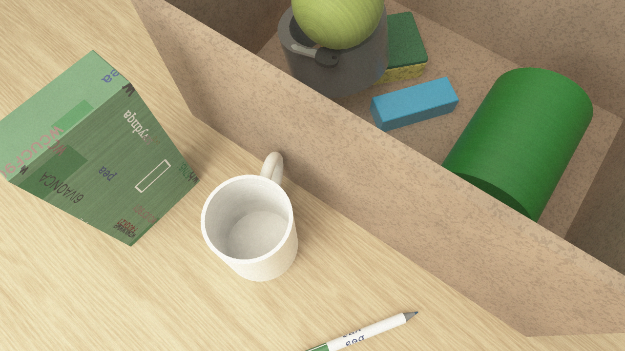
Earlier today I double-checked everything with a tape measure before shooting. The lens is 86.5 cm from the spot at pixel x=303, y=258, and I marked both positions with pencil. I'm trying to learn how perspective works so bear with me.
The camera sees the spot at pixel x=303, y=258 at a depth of 86.5 cm.
